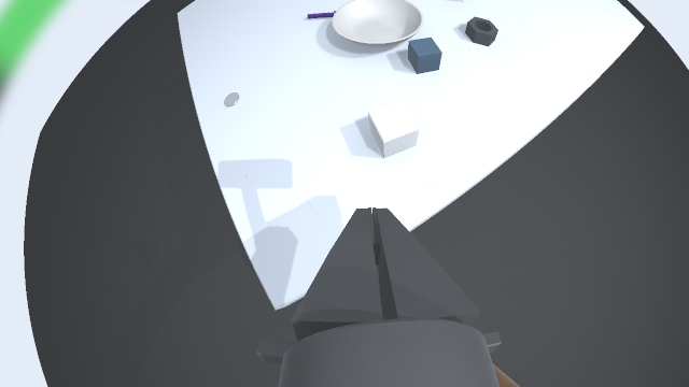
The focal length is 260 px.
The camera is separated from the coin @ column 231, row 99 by 0.298 m.
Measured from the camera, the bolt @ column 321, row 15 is 0.316 m away.
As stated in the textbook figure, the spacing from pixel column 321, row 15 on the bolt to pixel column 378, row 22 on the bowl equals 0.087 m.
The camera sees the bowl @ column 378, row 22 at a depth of 0.297 m.
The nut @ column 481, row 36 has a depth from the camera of 0.254 m.
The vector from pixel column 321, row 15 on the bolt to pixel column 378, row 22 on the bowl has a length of 0.087 m.
